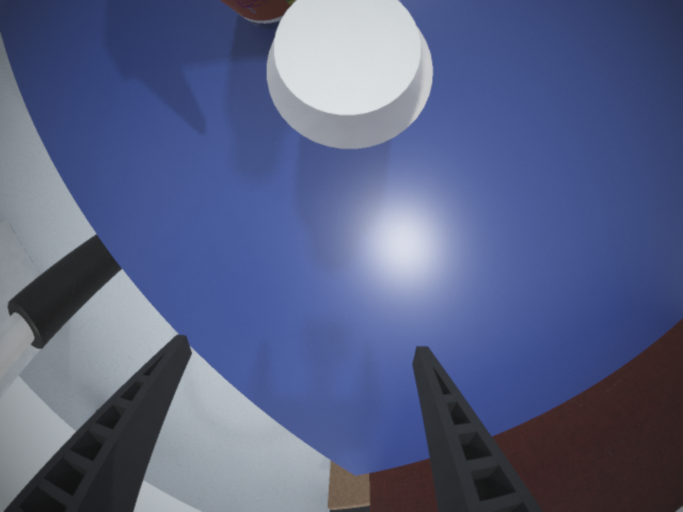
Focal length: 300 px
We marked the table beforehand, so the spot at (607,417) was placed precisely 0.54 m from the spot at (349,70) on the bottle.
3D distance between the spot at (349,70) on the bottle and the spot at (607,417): 0.54 m.
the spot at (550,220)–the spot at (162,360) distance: 0.249 m.
